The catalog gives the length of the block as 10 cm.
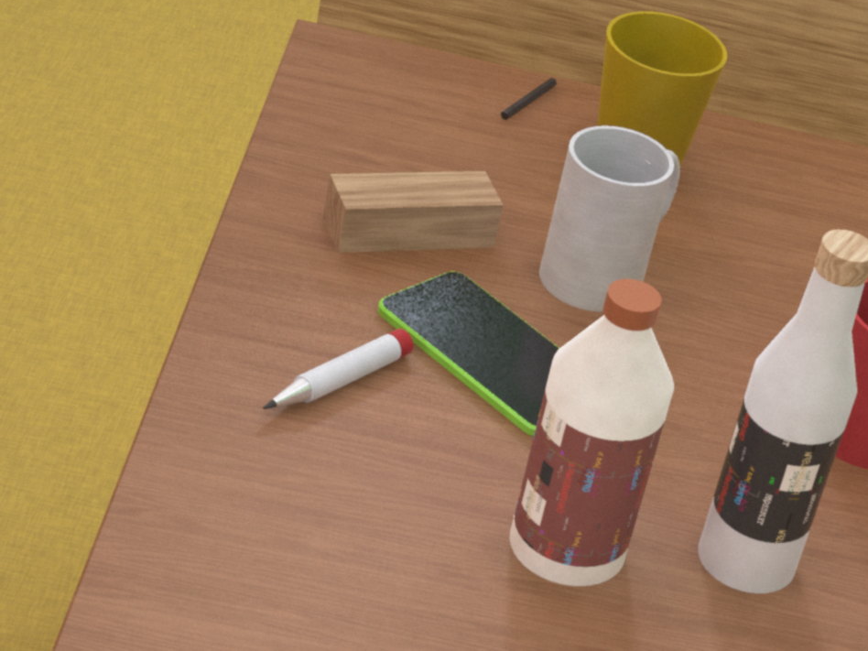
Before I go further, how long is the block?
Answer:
10 cm
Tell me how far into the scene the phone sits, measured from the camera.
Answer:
About 126 cm
